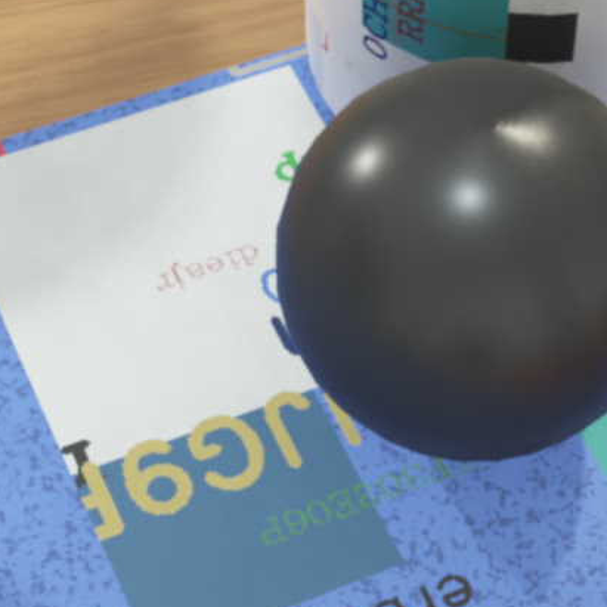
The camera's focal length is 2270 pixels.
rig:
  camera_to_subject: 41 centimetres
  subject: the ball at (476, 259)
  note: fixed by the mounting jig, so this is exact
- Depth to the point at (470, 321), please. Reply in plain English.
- The point at (470, 321) has a depth from the camera of 41.2 centimetres.
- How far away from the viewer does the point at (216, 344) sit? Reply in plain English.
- Along the camera's viewing axis, the point at (216, 344) is 48.8 centimetres out.
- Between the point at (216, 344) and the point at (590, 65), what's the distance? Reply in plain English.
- In the real scene, the point at (216, 344) and the point at (590, 65) are separated by 9.9 centimetres, point to point.
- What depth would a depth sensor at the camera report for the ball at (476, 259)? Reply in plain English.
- The depth of the ball at (476, 259) is 41 centimetres.
